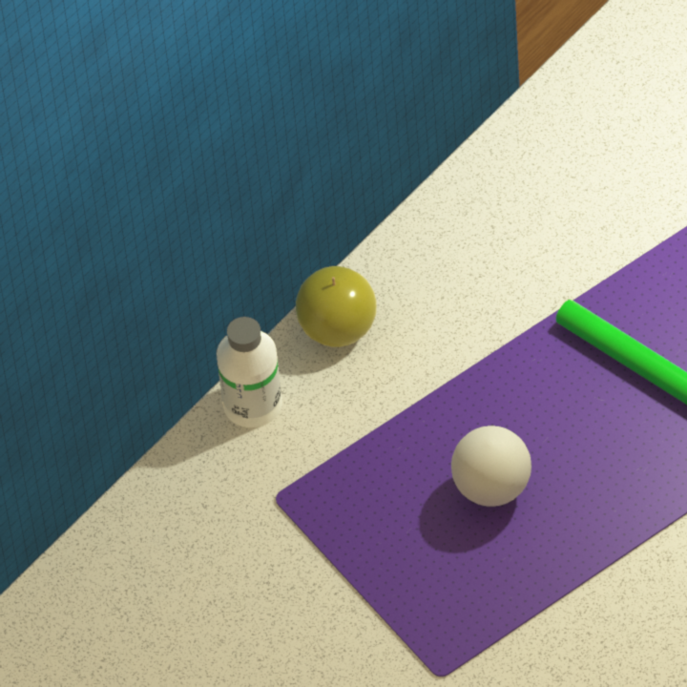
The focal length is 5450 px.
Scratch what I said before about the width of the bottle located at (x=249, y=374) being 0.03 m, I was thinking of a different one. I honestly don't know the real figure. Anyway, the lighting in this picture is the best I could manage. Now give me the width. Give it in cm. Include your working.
Depth ≈ 492.6 cm
Edge pixels: (220, 375), (277, 368)
Size in pixels = √((277 - 220)² + (375 - 368)²) = 57 px
Real size = depth × size in pixels / focal length = 492.6 × 57 / 5450 = 5.2 cm
